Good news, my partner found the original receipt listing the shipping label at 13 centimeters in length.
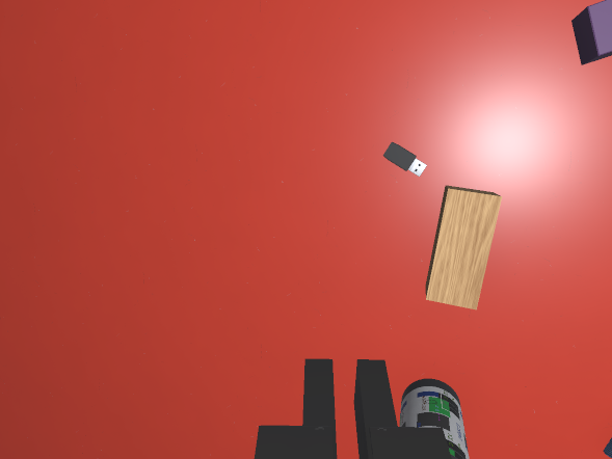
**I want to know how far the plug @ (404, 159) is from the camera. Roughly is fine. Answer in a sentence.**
The plug @ (404, 159) is at a depth of 38 centimeters.

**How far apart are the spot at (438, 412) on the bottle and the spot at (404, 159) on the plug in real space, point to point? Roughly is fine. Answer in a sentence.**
The segment joining the spot at (438, 412) on the bottle and the spot at (404, 159) on the plug has a length of 22 centimeters.

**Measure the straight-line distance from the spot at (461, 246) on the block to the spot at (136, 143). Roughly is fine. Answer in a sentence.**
A string stretched from the spot at (461, 246) on the block to the spot at (136, 143) would measure 34 centimeters.

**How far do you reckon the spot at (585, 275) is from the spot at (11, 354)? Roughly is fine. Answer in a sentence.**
Measured point to point, the spot at (585, 275) and the spot at (11, 354) are 64 centimeters apart.

